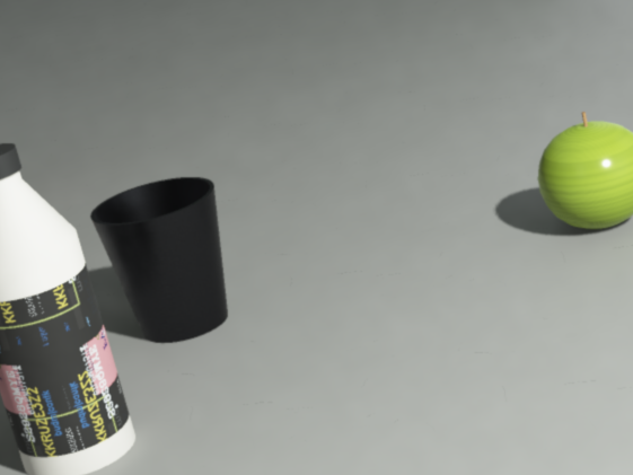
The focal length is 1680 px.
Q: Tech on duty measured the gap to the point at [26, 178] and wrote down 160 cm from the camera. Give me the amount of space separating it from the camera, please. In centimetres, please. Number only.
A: 160
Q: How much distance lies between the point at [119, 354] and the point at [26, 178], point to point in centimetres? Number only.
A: 51.4
